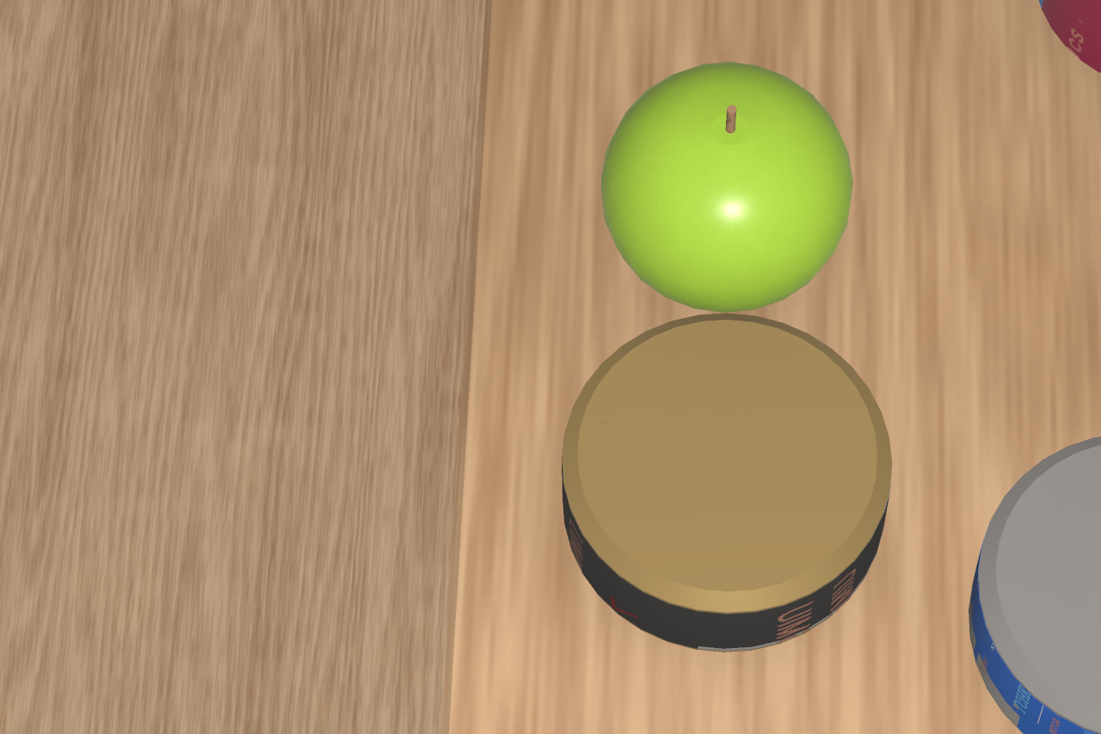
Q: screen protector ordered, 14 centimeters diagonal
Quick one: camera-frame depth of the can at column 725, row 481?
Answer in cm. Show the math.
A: Real size ≈ 8.4 cm
Edges: (561, 467), (887, 498)
Size in the image = sqrt((887 - 561)^2 + (498 - 467)^2) = 327 px
Focal length ≈ 3550 px
Depth = focal length * real size / size in the image = 3550 * 8.4 / 327 = 91.2 cm
